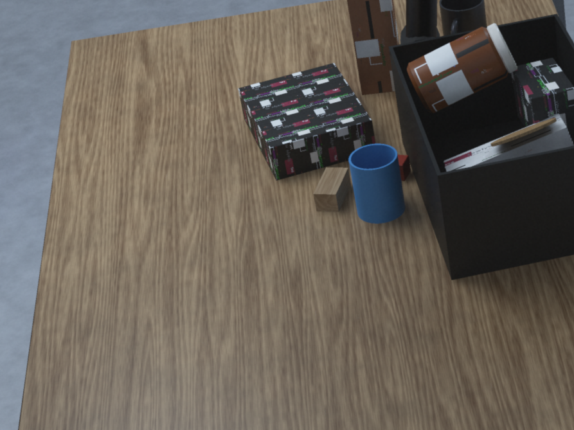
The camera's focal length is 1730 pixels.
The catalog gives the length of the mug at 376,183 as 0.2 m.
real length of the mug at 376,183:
0.2 m
